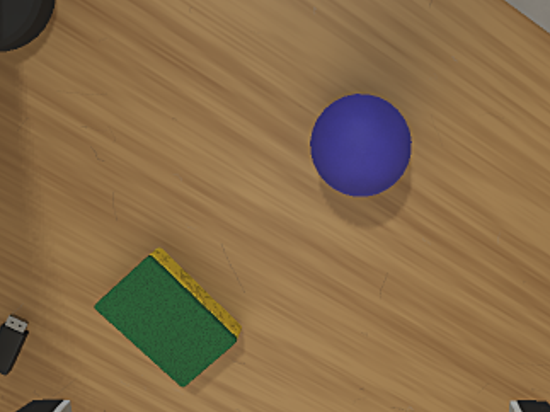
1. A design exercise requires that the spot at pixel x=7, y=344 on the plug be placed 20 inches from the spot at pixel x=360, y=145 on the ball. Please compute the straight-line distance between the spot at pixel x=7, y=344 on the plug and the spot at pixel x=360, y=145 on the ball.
12.2 inches
